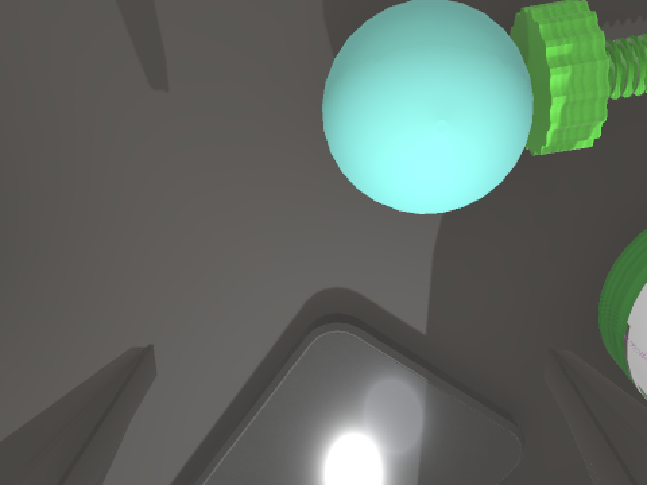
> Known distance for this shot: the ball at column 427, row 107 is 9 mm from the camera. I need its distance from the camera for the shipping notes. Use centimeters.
I think there's been a mix-up: it looks like 9 centimeters, not 9 mm.
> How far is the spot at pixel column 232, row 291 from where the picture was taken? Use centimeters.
About 14.6 centimeters
